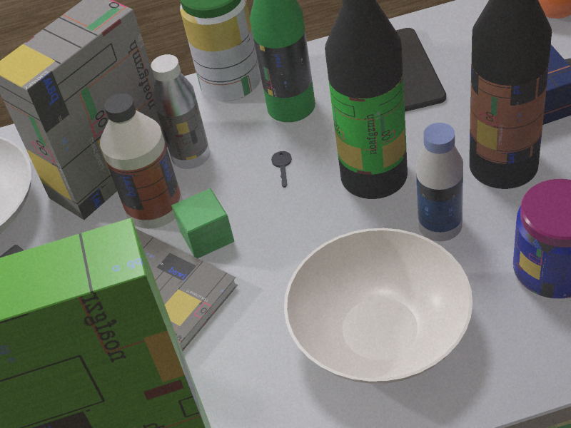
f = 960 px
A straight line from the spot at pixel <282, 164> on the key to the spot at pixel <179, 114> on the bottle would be 0.13m long.
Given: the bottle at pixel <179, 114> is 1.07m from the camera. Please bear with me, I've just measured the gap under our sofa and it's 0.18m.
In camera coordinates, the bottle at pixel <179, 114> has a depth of 1.07m.
